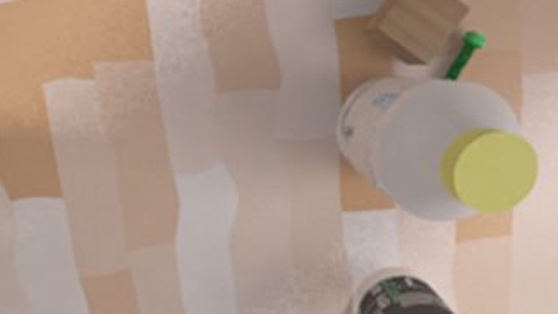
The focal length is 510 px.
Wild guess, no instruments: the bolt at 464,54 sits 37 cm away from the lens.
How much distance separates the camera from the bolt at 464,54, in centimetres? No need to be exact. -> 31
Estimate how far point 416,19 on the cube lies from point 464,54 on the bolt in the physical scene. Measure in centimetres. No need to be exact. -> 5
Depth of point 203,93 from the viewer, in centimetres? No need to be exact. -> 31
